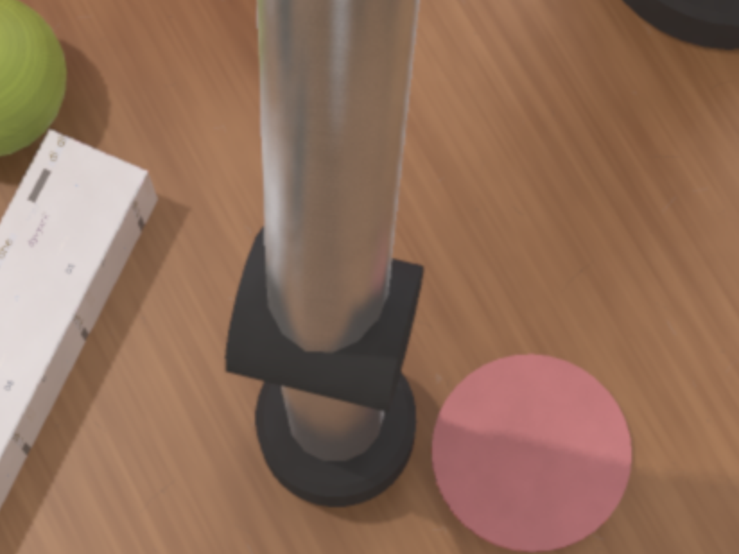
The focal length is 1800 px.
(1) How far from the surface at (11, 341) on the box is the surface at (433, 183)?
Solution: The surface at (11, 341) on the box and the surface at (433, 183) are 20.7 centimetres apart.
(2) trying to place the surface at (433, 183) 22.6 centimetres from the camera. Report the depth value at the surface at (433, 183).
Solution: In camera coordinates, the surface at (433, 183) has a depth of 84.2 centimetres.
